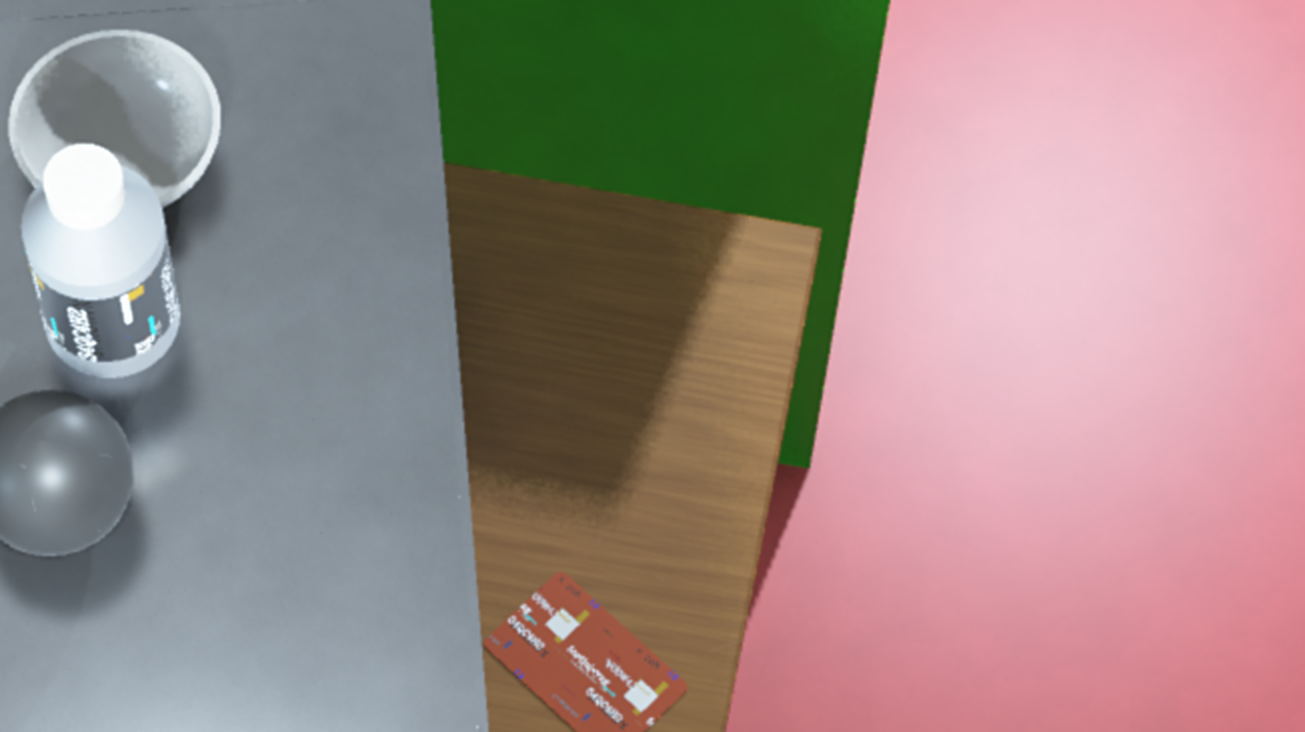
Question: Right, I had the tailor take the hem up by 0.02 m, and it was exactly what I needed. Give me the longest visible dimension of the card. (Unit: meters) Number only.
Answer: 0.08

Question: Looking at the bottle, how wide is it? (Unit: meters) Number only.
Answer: 0.05

